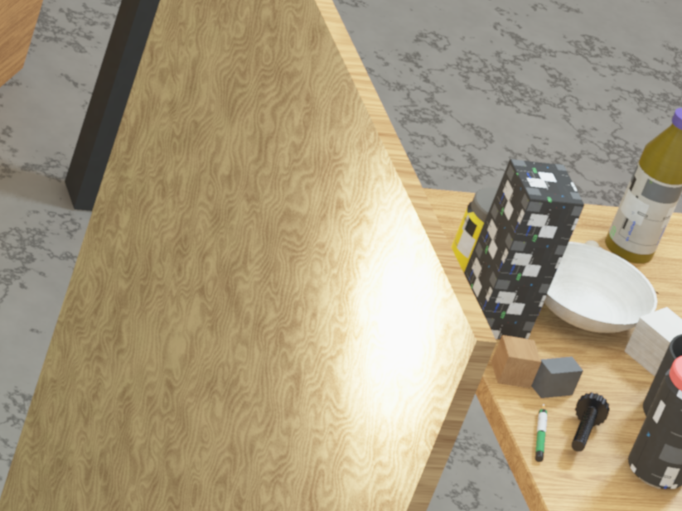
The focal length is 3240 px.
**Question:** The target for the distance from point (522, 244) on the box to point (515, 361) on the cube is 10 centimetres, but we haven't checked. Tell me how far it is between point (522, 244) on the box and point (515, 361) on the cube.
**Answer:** 13 centimetres

